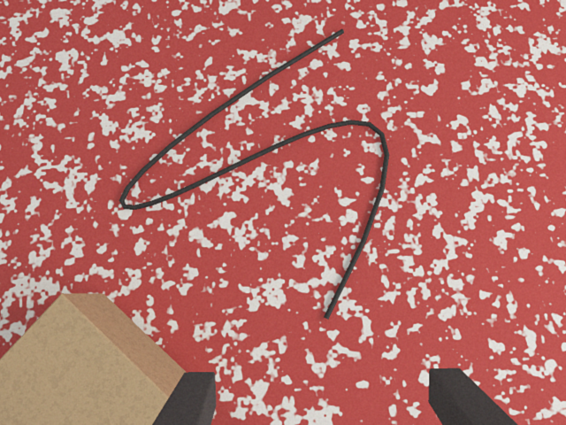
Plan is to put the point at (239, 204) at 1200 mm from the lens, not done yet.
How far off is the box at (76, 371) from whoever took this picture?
200 mm
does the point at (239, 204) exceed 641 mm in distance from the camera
no
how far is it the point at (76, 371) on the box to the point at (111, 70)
210 mm
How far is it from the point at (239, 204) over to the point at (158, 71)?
120 mm
